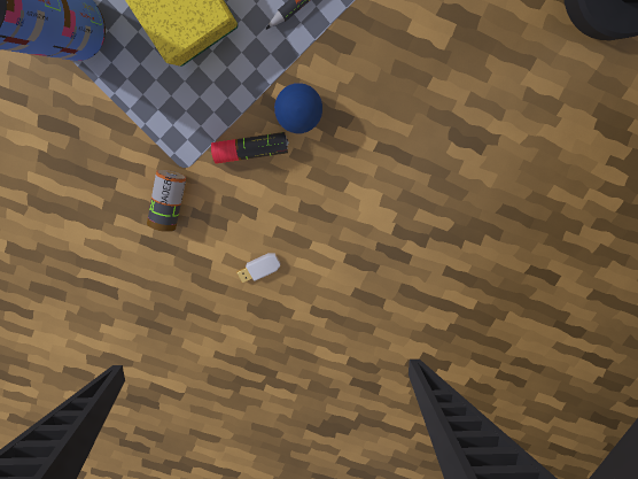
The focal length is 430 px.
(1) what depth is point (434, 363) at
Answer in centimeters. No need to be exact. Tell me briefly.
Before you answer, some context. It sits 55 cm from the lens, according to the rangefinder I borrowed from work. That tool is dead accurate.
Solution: It's 55 cm, as stated.
